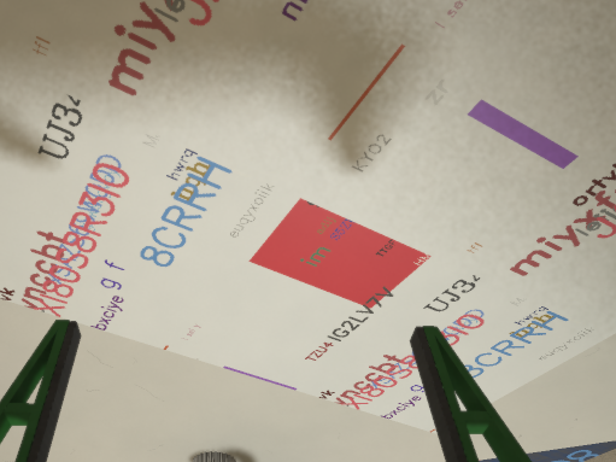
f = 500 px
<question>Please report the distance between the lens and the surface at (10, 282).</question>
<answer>Estimated at 17.9 cm.</answer>
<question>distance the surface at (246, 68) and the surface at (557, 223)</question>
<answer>Around 11.9 cm.</answer>
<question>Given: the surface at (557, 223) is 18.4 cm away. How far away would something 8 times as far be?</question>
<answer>That would be 147.2 cm.</answer>
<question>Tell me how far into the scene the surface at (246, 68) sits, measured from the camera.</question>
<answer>13.2 cm from the camera.</answer>
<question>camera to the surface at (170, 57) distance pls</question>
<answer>12.7 cm.</answer>
